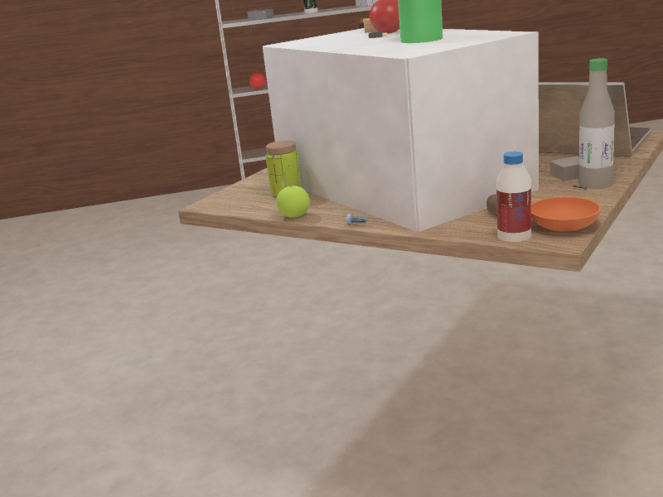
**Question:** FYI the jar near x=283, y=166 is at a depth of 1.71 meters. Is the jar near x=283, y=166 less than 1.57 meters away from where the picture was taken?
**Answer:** No

